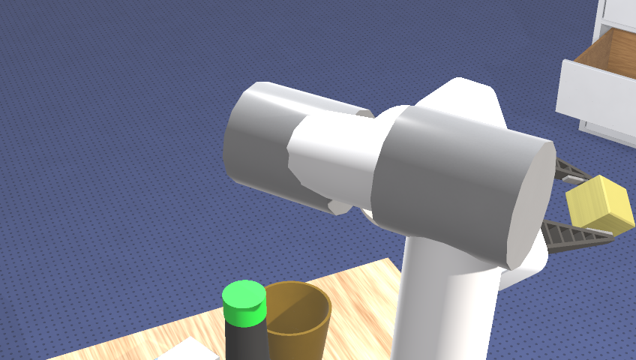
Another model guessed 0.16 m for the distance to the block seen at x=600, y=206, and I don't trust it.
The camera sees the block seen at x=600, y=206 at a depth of 0.7 m.
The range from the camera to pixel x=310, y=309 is 1.08 m.
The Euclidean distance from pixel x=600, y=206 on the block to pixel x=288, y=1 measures 3.01 m.
